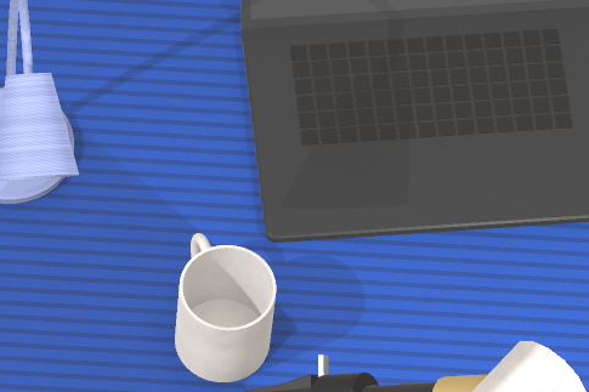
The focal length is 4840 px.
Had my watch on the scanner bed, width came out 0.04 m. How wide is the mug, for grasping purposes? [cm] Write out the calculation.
Depth ≈ 446.9 cm
Opposite edges: (178, 303), (272, 315)
Size in the image = √((272 − 178)² + (315 − 303)²) = 95 px
Physical size = depth × size in the image / focal length = 446.9 × 95 / 4840 = 8.8 cm
